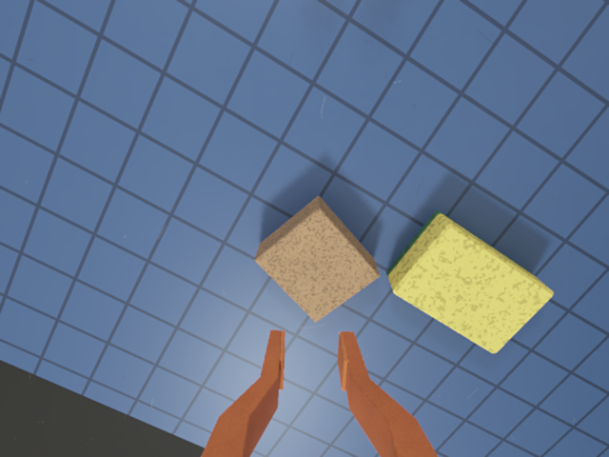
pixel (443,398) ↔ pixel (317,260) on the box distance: 186 millimeters
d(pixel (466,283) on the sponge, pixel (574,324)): 121 millimeters
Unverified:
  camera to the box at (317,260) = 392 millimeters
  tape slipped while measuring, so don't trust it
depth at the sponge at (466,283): 276 millimeters
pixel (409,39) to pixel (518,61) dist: 71 millimeters
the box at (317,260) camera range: 272 millimeters
